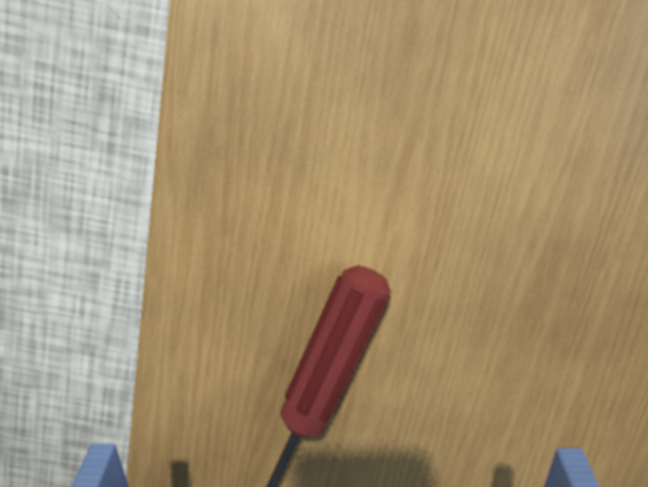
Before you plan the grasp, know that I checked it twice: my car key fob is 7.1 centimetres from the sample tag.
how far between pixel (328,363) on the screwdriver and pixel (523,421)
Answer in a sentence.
Measured in 3D, the distance from pixel (328,363) on the screwdriver to pixel (523,421) is 8.2 centimetres.
